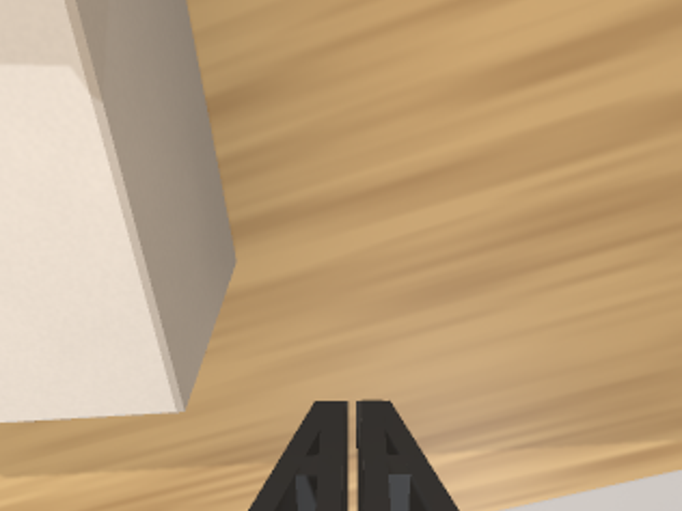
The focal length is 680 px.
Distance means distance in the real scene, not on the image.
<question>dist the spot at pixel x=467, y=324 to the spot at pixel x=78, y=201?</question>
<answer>roughly 8.5 cm</answer>
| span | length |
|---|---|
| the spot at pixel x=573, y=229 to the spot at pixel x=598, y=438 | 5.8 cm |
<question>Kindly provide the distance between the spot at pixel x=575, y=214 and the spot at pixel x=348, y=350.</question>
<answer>roughly 5.7 cm</answer>
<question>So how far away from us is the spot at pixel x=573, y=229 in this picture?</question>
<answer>roughly 13.6 cm</answer>
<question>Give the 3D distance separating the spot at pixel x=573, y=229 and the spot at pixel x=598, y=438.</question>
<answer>5.8 cm</answer>
